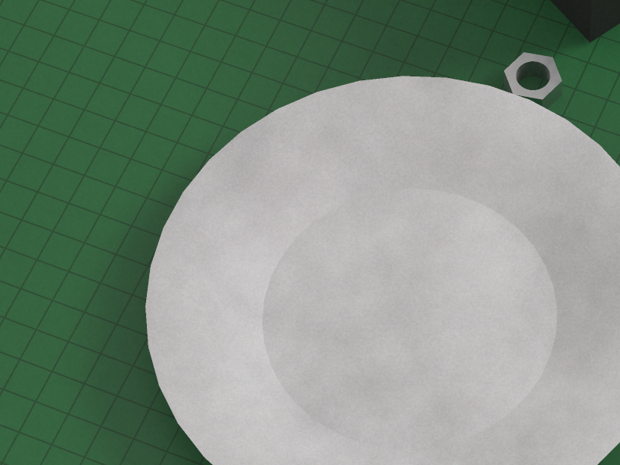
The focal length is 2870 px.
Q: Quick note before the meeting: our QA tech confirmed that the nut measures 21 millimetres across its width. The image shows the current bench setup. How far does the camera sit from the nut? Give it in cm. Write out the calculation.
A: Real size ≈ 2.1 cm (as stated)
Edge pixels: (509, 66), (561, 87)
Size in the image = √((561 - 509)² + (87 - 66)²) = 56 px
Depth = focal length · real size / size in the image = 2870 · 2.1 / 56 = 107.6 cm
